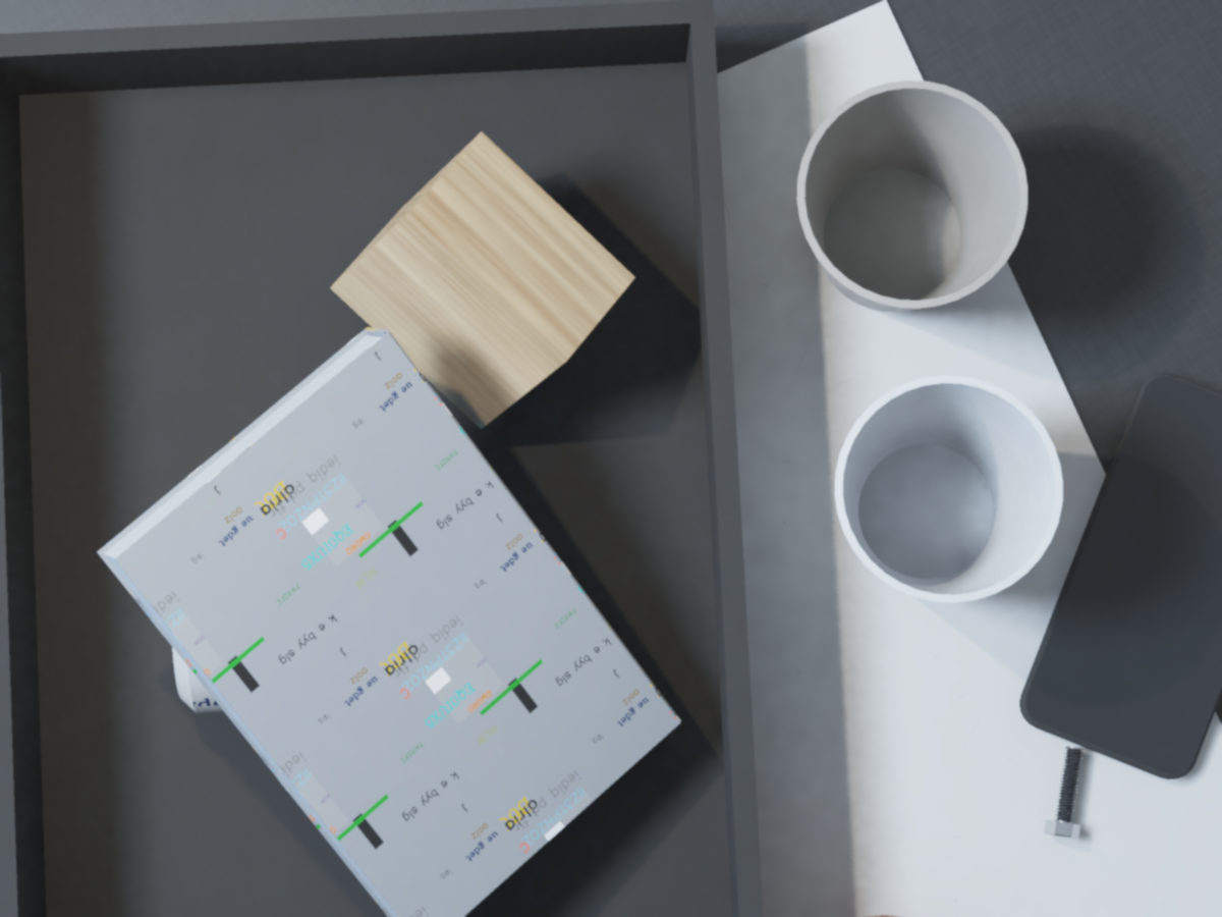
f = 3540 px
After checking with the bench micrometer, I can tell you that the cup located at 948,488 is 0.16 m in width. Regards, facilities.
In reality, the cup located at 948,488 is 0.16 m wide.
